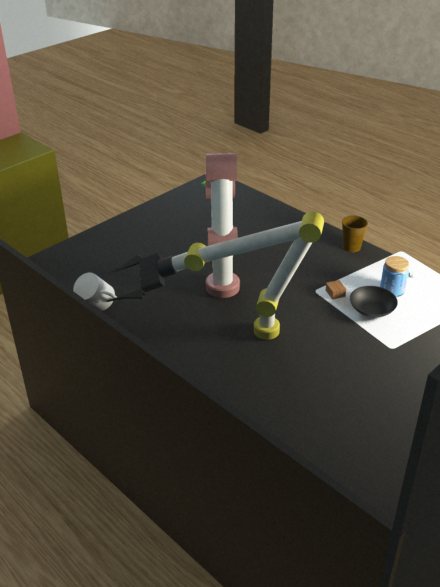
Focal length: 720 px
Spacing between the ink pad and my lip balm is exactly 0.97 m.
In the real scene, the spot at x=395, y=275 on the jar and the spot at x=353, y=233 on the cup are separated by 0.27 m, point to point.
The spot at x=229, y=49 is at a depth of 6.06 m.
